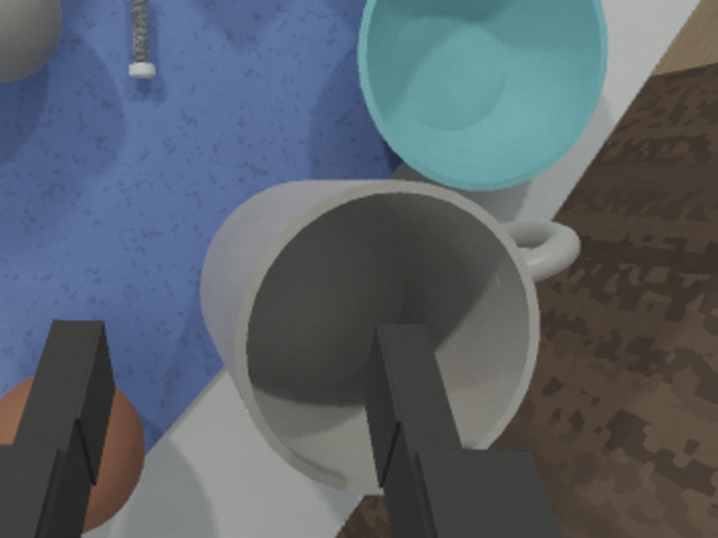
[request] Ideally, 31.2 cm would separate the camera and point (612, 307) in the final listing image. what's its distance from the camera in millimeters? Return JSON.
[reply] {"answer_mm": 681}
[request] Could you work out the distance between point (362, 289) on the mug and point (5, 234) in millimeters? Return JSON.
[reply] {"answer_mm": 141}
